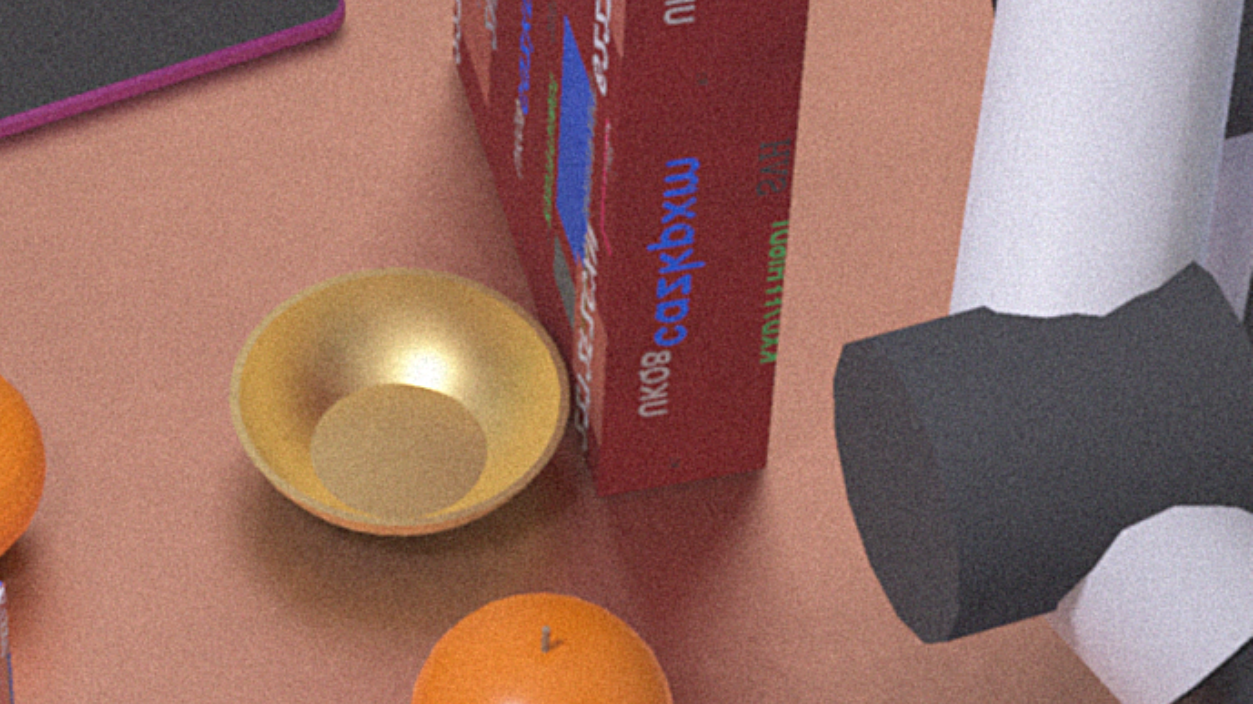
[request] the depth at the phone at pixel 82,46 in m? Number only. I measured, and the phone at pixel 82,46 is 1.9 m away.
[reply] 1.9
